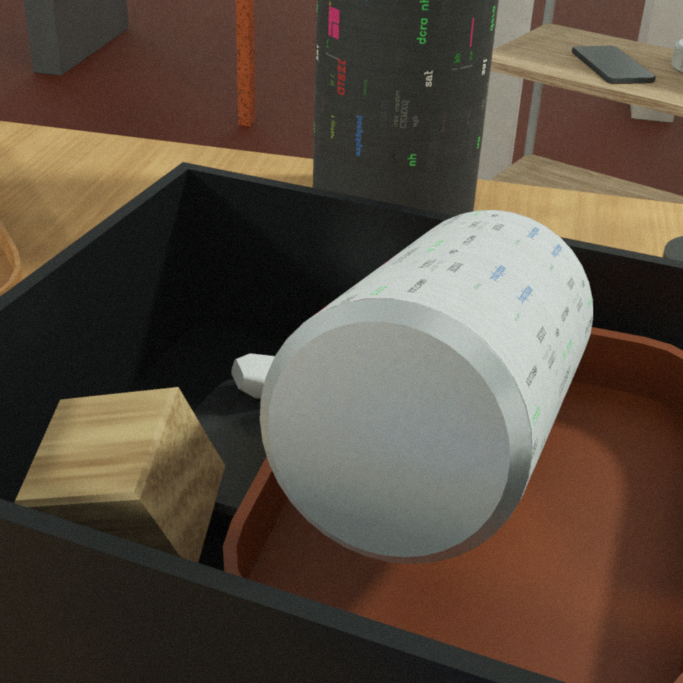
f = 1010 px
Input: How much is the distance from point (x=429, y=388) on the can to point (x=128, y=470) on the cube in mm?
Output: 98
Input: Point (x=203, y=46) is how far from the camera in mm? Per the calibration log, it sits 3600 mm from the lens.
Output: 3600
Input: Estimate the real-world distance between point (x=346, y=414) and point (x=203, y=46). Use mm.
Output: 3566
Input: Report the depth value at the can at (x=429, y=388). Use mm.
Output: 222
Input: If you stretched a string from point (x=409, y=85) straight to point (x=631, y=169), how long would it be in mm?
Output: 2500
